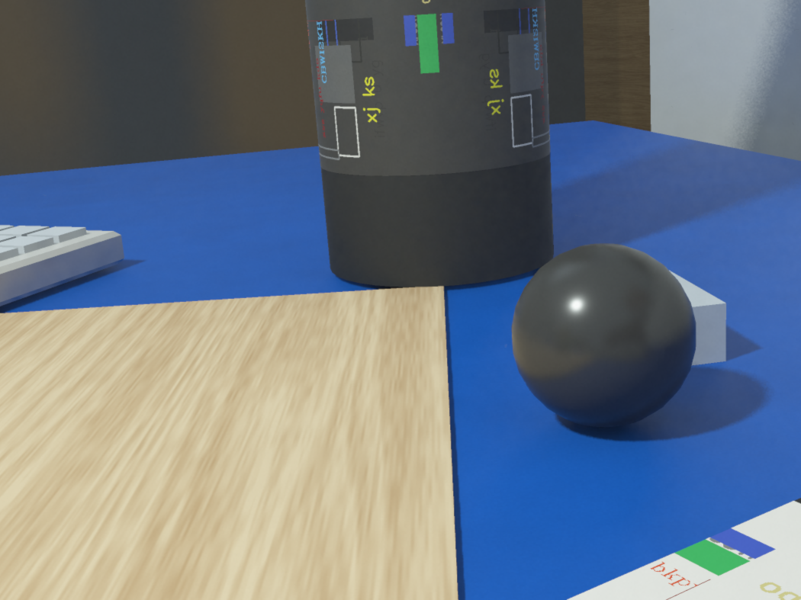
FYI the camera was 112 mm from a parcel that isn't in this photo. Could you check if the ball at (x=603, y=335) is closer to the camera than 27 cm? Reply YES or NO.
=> YES
